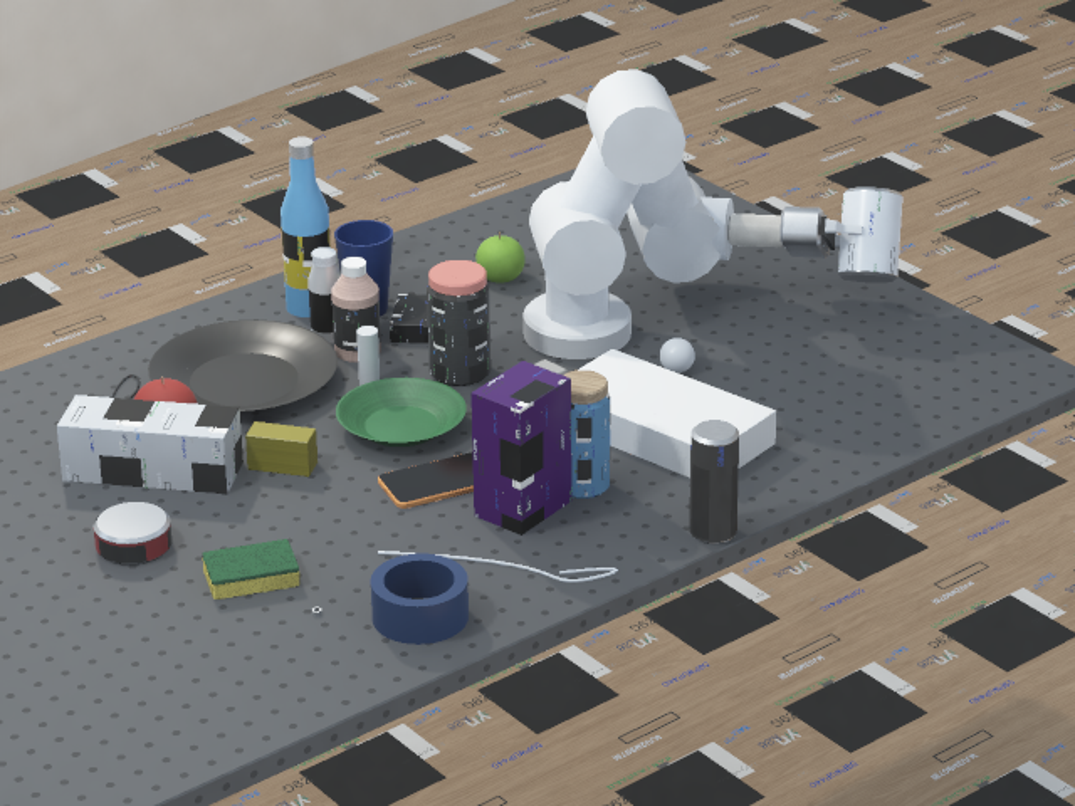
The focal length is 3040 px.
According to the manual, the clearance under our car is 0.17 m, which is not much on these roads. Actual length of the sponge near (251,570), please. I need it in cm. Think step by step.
Distance ≈ 330.3 cm
Opposite edges: (206, 576), (296, 562)
Size in pixels = sqrt((296 - 206)^2 + (576 - 562)^2) = 91 px
Physical size = distance * size in pixels / focal length = 330.3 * 91 / 3040 = 9.9 cm
